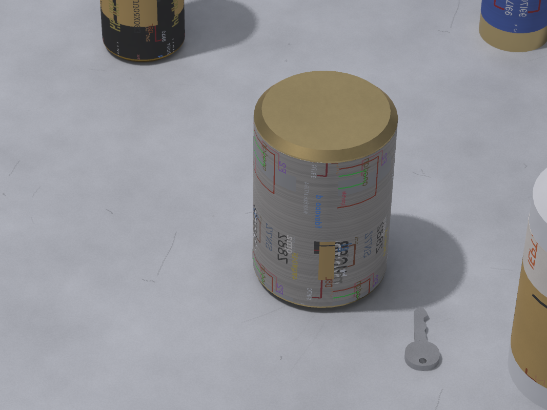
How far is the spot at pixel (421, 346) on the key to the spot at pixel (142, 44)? About 0.295 m
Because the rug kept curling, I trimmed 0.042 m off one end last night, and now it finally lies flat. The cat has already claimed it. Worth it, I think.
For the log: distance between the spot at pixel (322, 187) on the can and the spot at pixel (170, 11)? About 0.25 m
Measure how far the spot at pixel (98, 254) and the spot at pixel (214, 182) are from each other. About 0.089 m
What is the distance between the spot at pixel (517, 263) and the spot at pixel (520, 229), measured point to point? About 0.029 m
